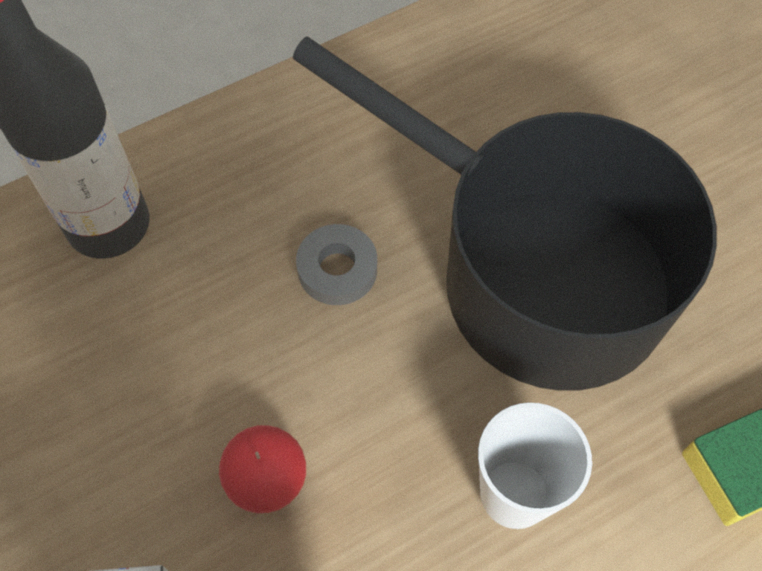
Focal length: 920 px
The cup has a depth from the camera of 0.72 m.
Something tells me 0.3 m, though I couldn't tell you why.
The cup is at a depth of 0.72 m.
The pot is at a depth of 0.82 m.
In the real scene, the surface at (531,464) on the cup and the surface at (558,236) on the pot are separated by 0.21 m, point to point.
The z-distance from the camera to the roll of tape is 0.78 m.
